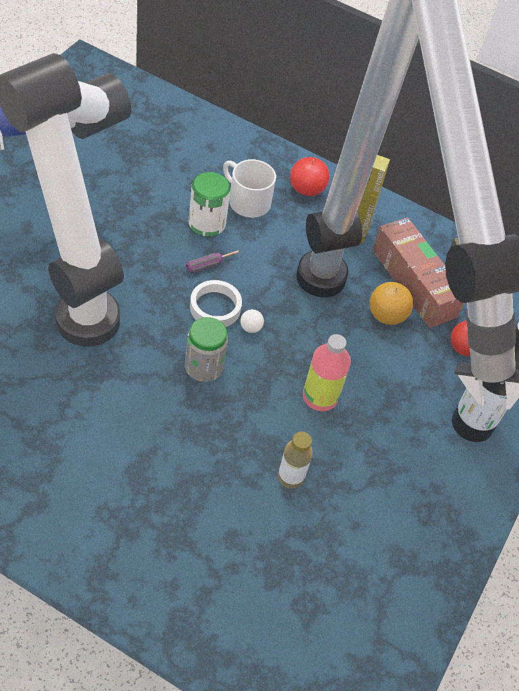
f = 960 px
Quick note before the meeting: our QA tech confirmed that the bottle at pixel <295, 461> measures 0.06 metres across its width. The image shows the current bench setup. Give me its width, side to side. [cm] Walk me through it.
Actual size ≈ 6.0 cm (given)
There's nothing to calculate: the width is 6.0 cm.
